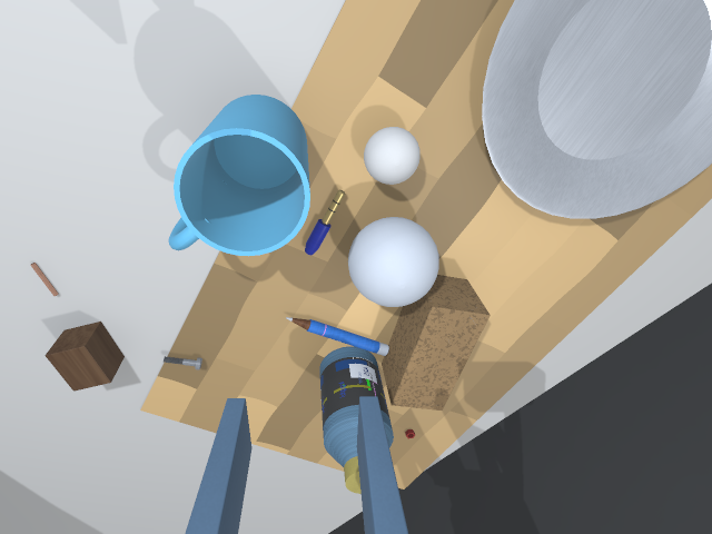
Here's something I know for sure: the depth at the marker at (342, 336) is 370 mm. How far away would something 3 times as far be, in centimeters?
It works out to 111 centimeters.
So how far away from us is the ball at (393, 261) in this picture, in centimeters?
That's 27.7 centimeters.
